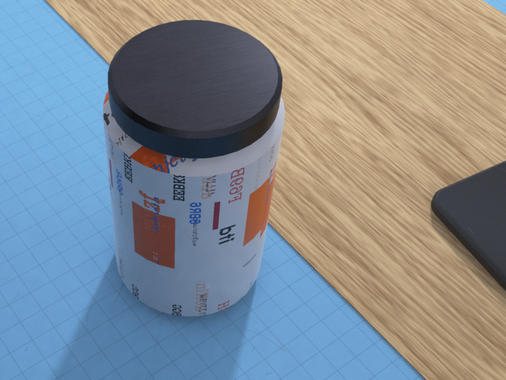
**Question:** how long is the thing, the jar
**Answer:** 14.2 cm.

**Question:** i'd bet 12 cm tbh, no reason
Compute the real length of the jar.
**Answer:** 14.2 cm.

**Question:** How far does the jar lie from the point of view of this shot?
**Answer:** 29.4 cm.

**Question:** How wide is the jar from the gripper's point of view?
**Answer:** 7.2 cm.

